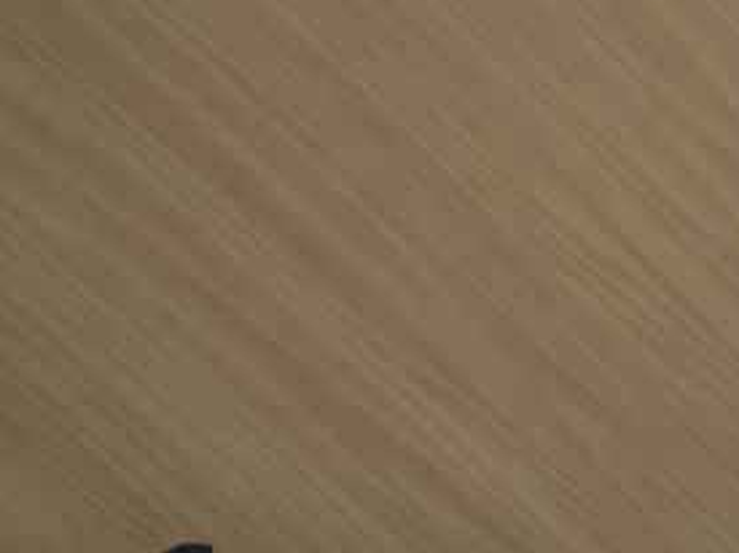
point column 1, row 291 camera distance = 0.15m
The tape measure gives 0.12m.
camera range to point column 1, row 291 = 0.12m
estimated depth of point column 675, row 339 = 0.1m
